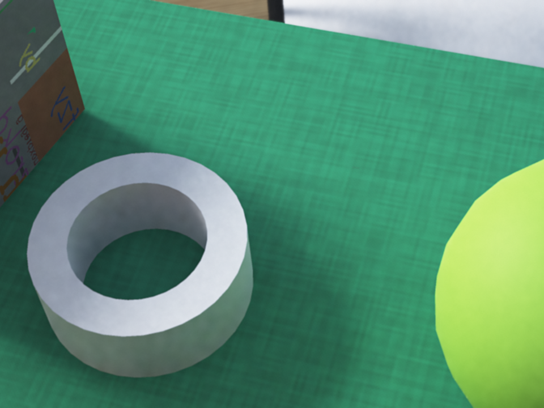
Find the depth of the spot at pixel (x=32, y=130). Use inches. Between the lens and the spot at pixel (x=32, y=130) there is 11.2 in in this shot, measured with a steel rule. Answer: 11.2 in
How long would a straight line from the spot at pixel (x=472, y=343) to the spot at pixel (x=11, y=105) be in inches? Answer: approx. 4.9 in
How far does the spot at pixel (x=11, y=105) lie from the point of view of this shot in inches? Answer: approx. 10.7 in
